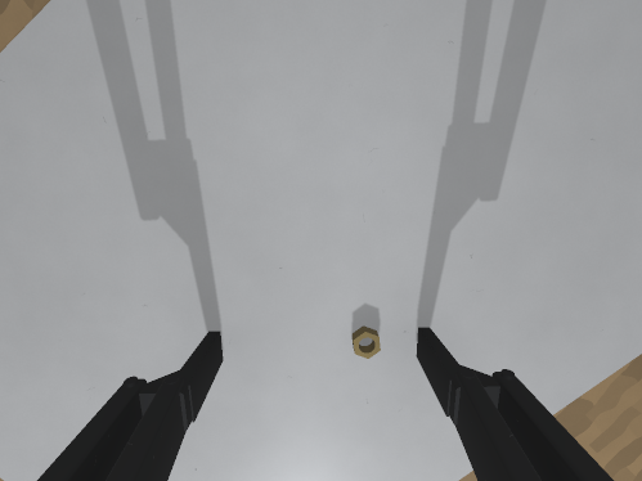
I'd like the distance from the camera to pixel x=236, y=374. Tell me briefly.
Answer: Roughly 17.3 centimetres.
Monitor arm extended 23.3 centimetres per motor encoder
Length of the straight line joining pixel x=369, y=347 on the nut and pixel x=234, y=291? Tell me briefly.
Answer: The distance is about 7.3 centimetres.
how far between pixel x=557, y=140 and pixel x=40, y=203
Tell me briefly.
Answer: Somewhere around 23.7 centimetres.
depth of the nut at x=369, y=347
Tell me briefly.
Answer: The camera is 16.9 centimetres from the nut at x=369, y=347.
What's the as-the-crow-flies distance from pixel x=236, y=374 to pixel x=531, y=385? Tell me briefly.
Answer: Straight line: 15.7 centimetres.
